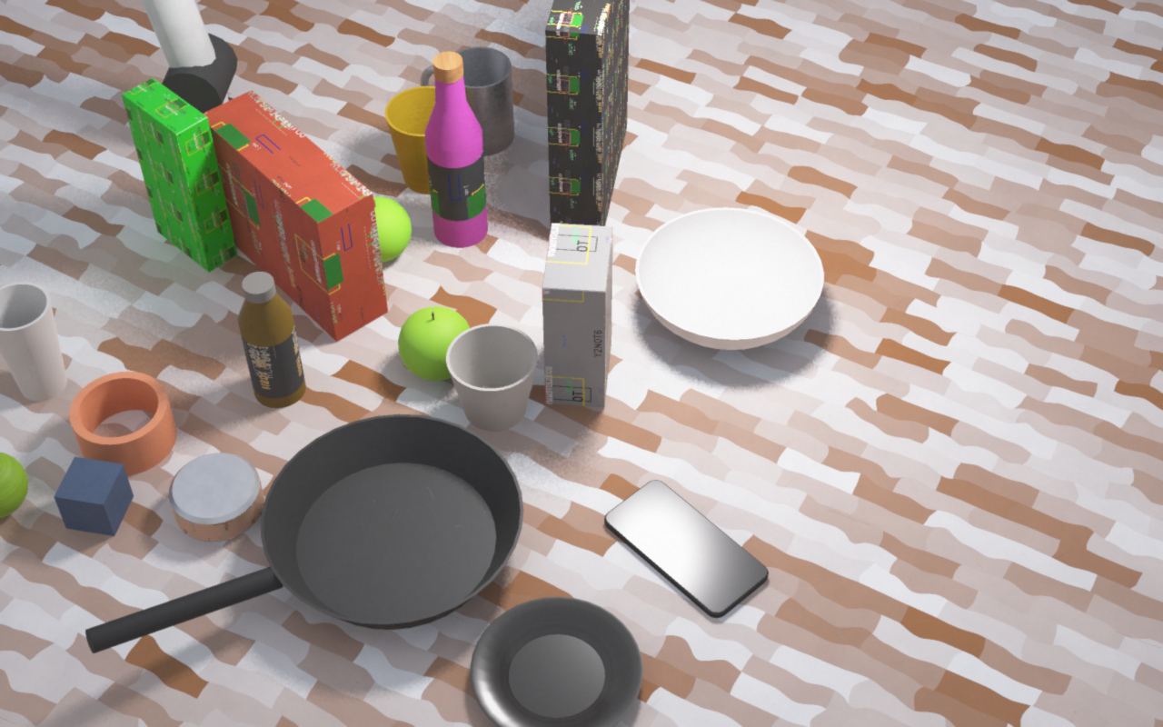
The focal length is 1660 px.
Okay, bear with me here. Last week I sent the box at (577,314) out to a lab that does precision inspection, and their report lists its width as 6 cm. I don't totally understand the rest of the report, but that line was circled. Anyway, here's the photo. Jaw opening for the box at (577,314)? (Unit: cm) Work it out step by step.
Physical size ≈ 6.0 cm (your figure)
So the width is 6.0 cm.
